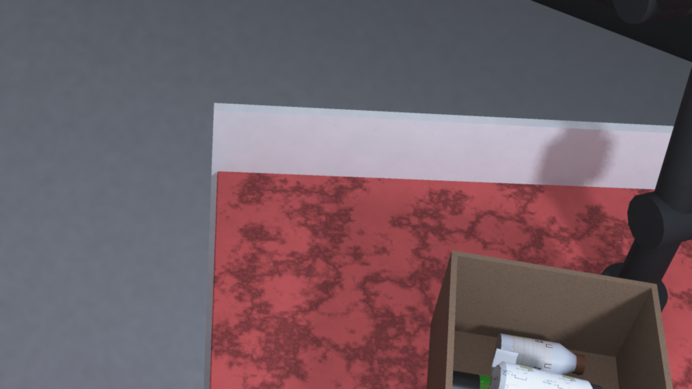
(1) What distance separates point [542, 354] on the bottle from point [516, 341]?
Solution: about 0.04 meters
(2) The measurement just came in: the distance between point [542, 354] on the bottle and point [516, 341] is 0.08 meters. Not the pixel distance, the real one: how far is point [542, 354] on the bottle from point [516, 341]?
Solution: 0.08 meters
